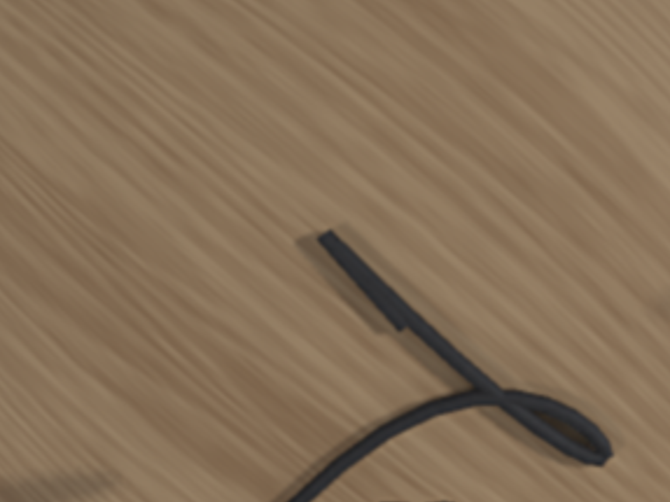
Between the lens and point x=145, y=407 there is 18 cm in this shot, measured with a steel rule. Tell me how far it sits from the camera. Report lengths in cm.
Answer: 18 cm
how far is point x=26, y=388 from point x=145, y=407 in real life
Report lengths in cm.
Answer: approximately 5 cm
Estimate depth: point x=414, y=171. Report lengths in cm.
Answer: approximately 16.3 cm
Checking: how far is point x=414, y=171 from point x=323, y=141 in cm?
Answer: approximately 2.7 cm
